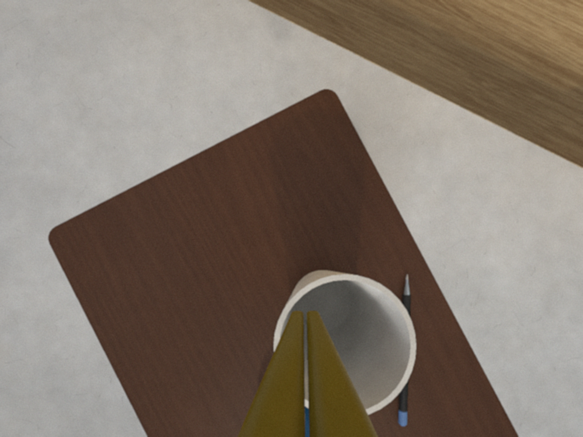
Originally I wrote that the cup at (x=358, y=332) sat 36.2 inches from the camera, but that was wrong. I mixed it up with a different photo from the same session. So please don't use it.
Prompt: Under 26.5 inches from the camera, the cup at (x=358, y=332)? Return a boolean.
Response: True

